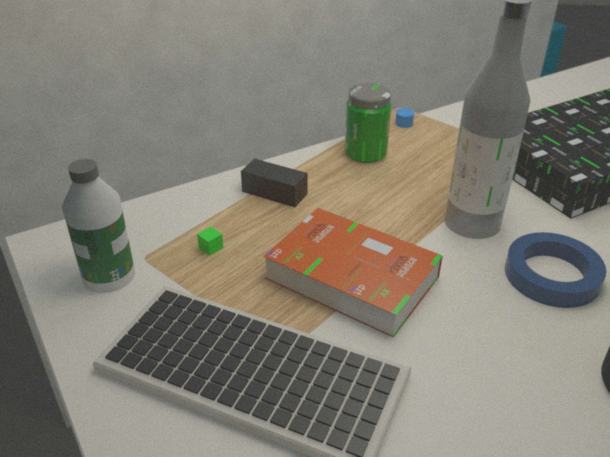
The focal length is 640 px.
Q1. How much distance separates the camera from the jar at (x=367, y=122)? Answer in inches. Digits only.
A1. 37.3

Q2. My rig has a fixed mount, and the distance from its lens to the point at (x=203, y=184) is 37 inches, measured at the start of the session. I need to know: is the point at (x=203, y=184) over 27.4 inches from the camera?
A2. yes

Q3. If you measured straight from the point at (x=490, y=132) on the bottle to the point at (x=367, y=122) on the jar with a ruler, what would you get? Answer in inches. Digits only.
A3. 9.2

